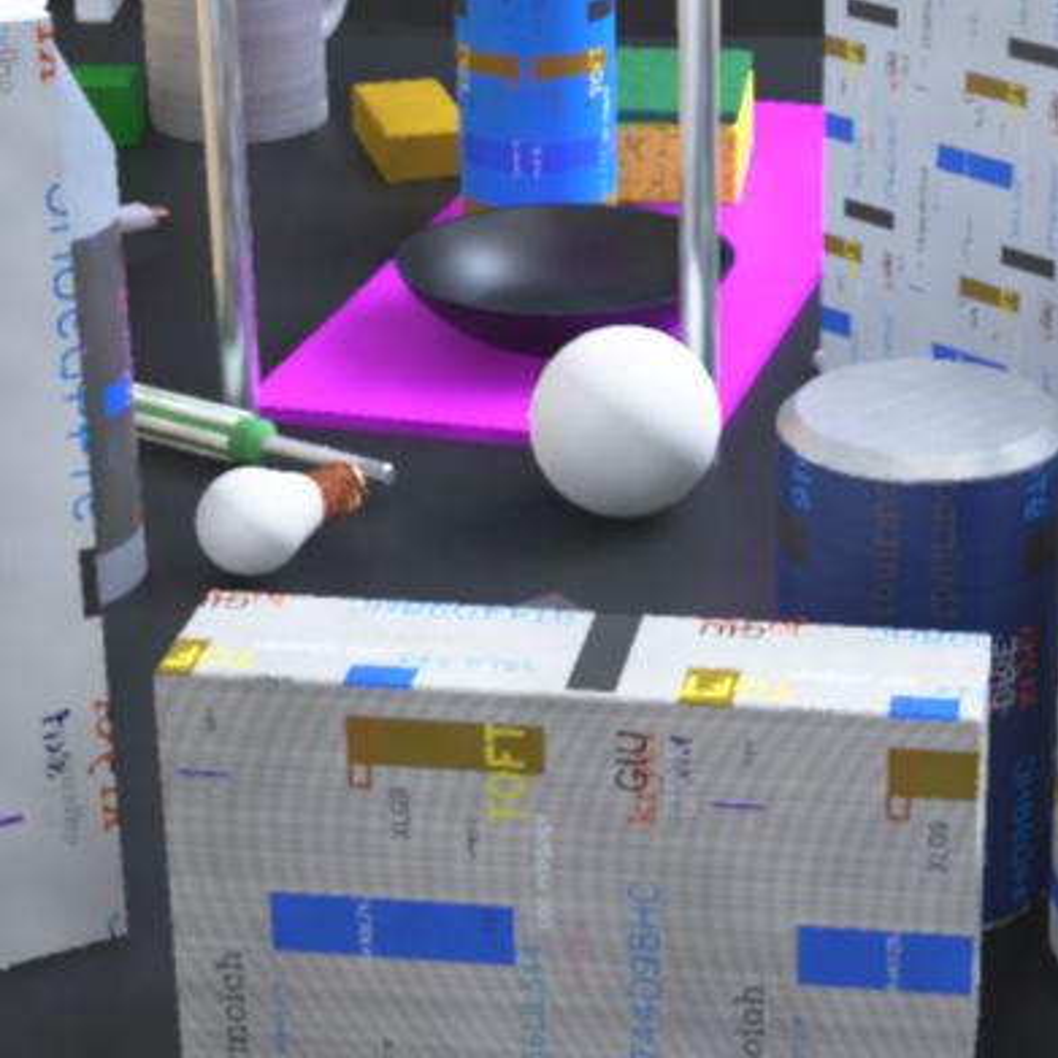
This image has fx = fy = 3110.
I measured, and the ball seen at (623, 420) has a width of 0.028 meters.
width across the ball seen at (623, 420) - 0.028 meters.
